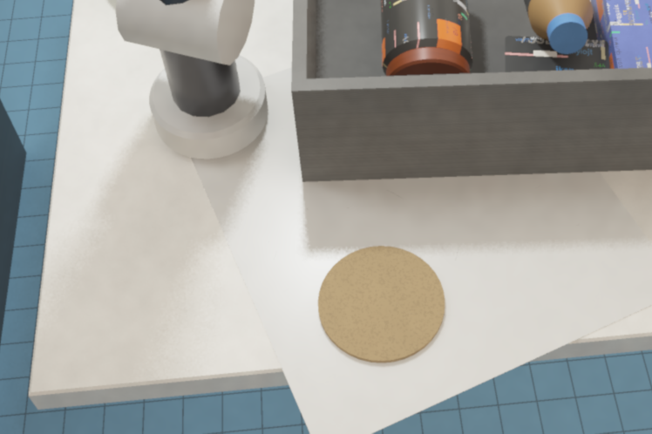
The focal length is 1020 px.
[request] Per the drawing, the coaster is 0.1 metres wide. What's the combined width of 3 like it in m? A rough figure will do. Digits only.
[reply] 0.3
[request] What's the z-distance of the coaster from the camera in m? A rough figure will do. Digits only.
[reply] 0.81
